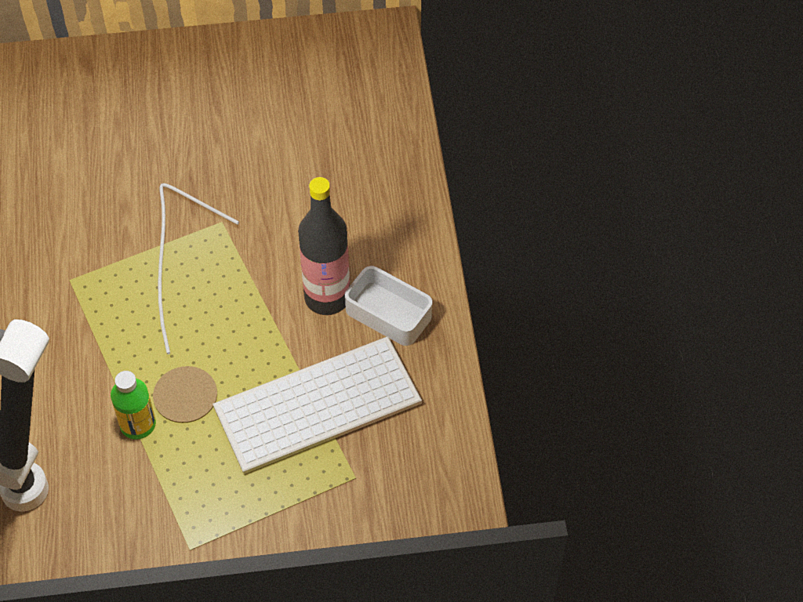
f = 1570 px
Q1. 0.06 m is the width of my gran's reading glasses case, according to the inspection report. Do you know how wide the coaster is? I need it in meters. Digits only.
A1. 0.1

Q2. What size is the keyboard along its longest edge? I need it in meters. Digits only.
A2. 0.3

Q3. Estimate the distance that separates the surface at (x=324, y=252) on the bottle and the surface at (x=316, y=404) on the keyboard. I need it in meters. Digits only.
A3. 0.24

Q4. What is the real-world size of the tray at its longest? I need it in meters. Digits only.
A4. 0.14

